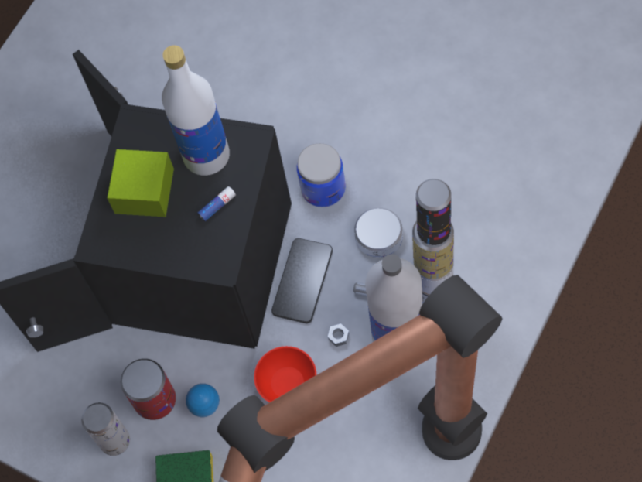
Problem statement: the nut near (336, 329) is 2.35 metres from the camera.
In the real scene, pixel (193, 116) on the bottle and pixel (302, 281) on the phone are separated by 0.48 metres, point to point.
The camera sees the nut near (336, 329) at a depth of 2.35 metres.
